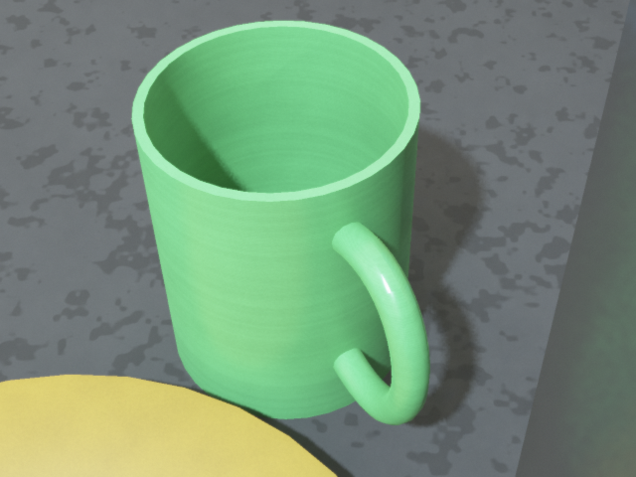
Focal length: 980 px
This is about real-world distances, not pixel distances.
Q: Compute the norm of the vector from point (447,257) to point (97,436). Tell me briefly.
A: Roughly 13.9 cm.
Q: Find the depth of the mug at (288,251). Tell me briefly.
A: Depth: 25.4 cm.
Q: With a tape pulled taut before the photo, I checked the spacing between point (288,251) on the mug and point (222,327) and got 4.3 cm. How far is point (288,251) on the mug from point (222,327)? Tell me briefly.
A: According to the information above, 4.3 cm.
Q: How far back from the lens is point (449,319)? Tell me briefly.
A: It's 35 cm away.
